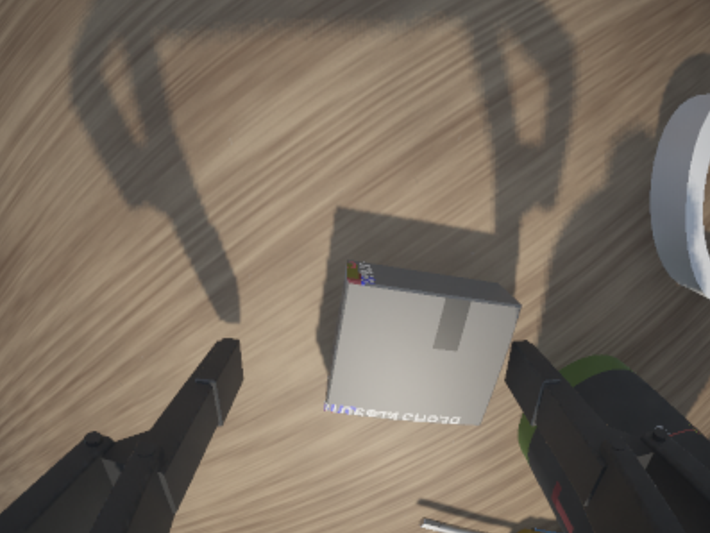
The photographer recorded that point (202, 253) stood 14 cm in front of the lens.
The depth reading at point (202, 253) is 14 cm.
